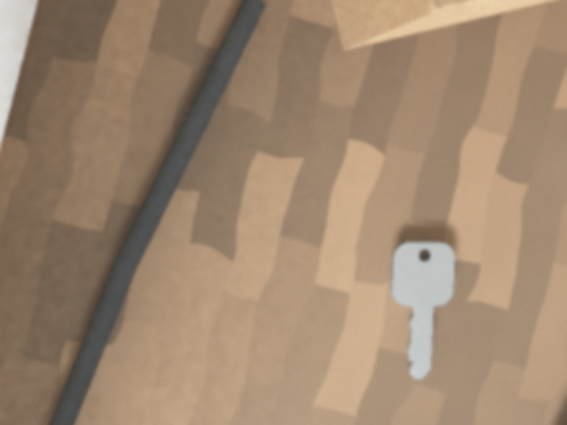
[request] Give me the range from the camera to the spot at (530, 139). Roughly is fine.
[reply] approximately 0.29 m
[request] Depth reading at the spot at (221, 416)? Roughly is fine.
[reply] approximately 0.28 m
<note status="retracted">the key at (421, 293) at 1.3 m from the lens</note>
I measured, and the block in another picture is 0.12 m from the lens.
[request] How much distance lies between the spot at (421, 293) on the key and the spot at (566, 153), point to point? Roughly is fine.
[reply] approximately 0.06 m
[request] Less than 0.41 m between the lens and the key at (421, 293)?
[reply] yes
